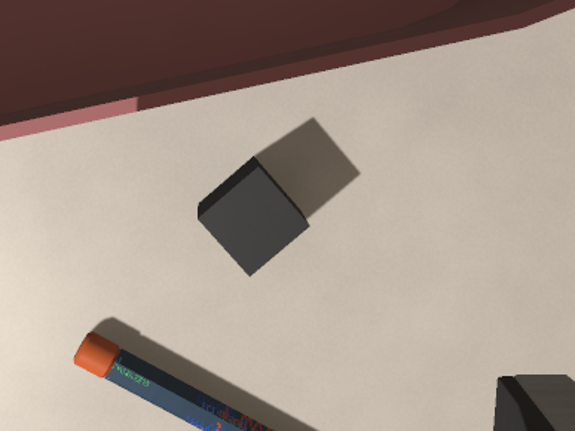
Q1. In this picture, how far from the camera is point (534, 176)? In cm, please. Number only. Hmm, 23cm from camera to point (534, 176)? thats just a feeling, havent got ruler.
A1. 22.3

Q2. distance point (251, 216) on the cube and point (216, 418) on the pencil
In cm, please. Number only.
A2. 6.1

